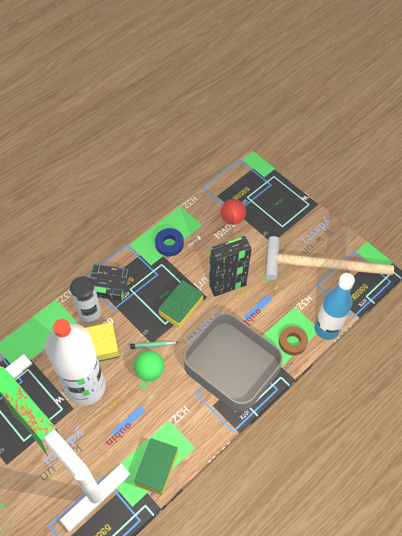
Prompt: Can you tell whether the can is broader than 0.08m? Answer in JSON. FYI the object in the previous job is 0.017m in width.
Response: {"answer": false}

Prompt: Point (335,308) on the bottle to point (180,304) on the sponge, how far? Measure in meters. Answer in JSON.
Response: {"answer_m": 0.35}

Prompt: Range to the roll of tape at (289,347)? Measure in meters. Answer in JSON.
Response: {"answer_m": 1.49}

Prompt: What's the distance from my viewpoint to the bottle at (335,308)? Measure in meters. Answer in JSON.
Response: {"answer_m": 1.39}

